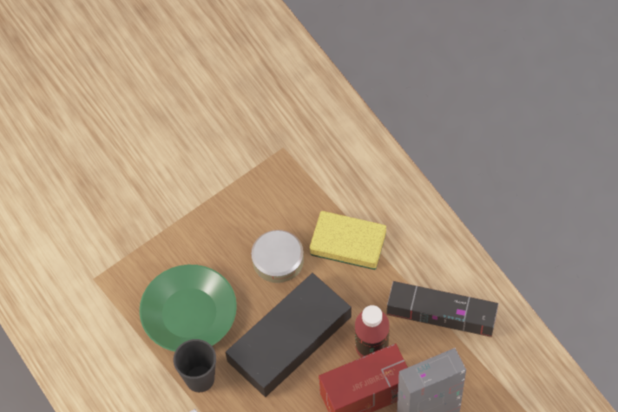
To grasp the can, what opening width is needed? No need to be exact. 8 cm.
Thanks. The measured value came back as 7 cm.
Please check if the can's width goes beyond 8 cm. No.
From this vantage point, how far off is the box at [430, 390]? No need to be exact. 185 cm.
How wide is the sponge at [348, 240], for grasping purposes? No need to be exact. 7 cm.
